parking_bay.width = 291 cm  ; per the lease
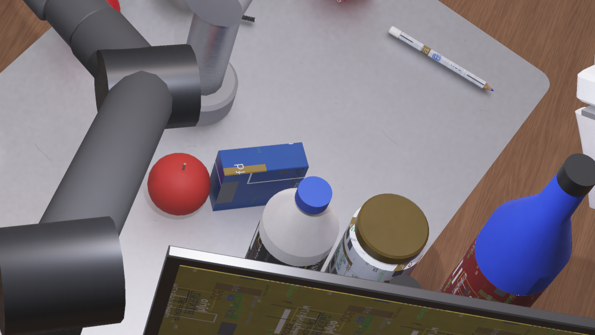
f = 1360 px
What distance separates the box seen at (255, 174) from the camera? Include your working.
Physical span ≈ 9.3 cm
Edges: (210, 181), (306, 171)
Apparent span = sqrt((306 - 210)^2 + (181 - 171)^2) = 97 px
Depth = focal length * physical span / apparent span = 1360 * 9.3 / 97 = 130.4 cm
